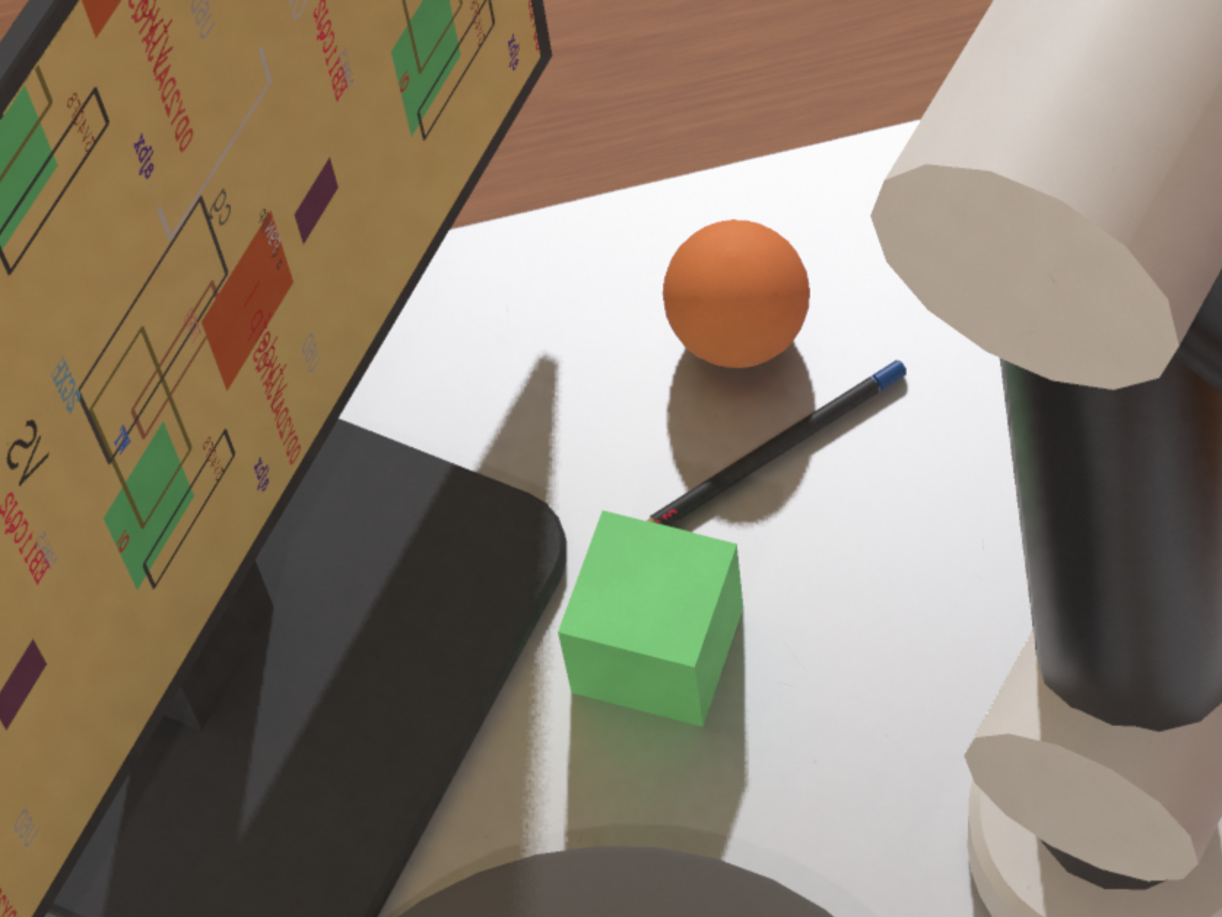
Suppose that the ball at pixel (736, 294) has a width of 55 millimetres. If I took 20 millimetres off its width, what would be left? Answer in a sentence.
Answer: That would be 35 millimetres.
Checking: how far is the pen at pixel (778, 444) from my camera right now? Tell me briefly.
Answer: 1247 millimetres from the camera.
